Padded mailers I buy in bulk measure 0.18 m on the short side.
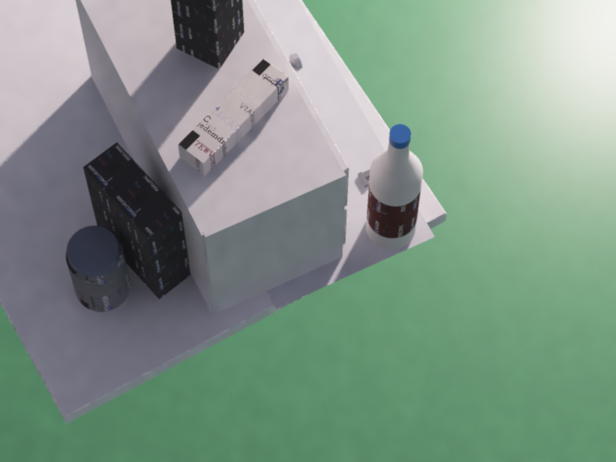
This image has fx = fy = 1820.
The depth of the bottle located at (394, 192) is 2.59 m.
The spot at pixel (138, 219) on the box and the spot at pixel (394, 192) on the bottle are 0.36 m apart.
